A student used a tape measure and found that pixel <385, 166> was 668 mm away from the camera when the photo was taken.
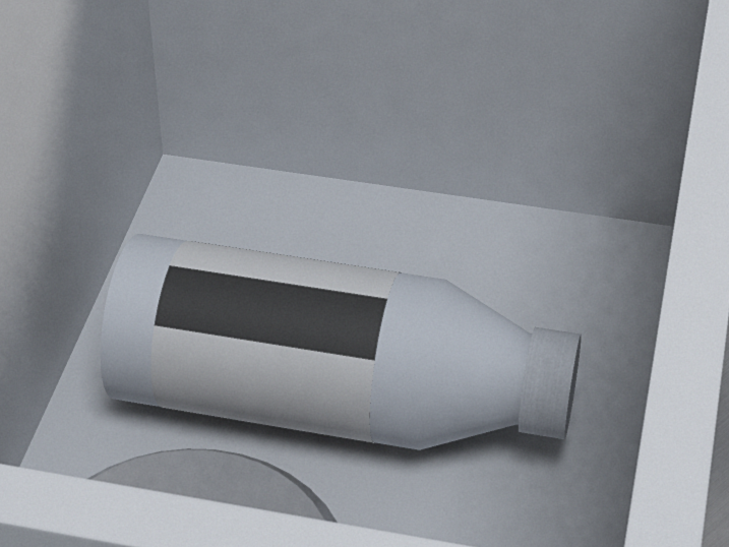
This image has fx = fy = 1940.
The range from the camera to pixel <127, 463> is 535 mm.
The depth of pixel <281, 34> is 638 mm.
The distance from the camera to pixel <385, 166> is 668 mm.
